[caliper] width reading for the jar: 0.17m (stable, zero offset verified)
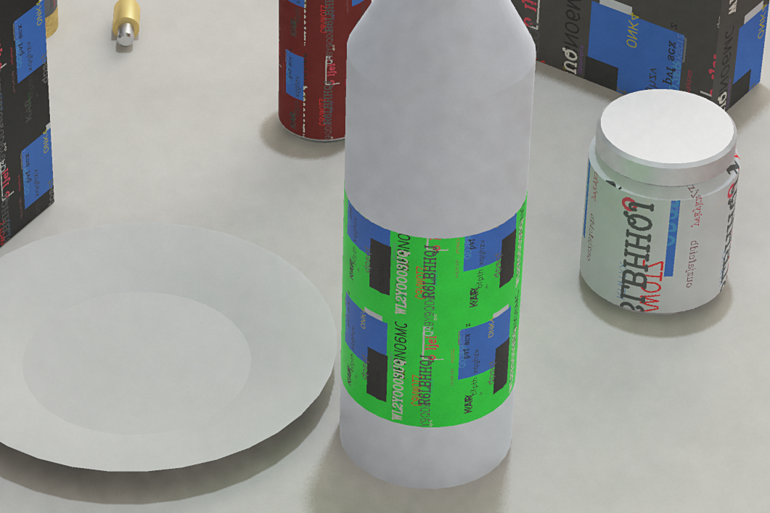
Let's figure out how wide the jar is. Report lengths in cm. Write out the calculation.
Actual size ~ 17.0 cm, as given
No estimate is needed, so the answer is 17.0 cm.
